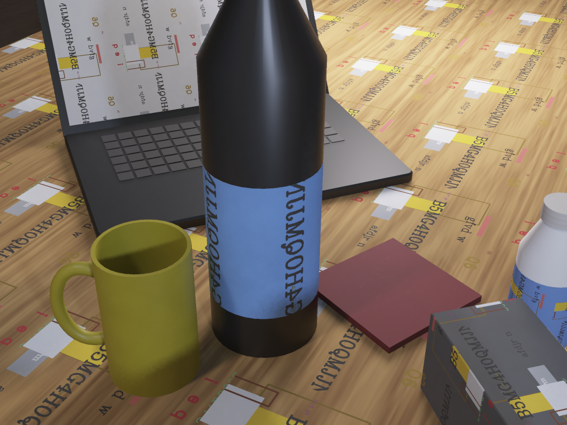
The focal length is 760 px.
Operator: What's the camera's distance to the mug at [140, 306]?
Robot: The depth at the mug at [140, 306] is 51.7cm.
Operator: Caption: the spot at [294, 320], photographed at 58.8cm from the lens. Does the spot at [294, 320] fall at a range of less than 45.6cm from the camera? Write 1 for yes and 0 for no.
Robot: 0
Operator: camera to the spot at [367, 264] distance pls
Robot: The camera sees the spot at [367, 264] at a depth of 69.2cm.
